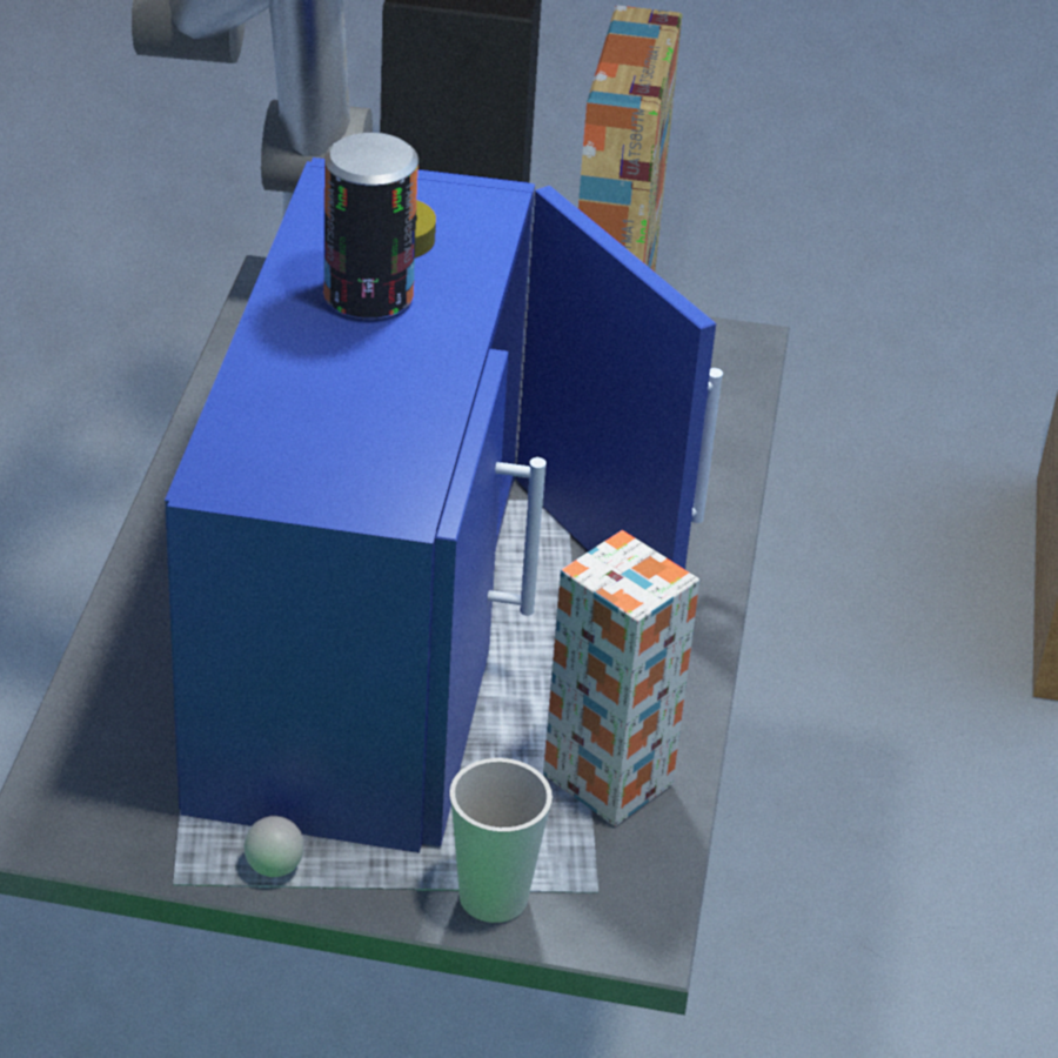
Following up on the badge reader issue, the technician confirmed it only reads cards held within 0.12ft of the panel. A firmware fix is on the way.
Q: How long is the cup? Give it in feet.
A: ~0.4ft
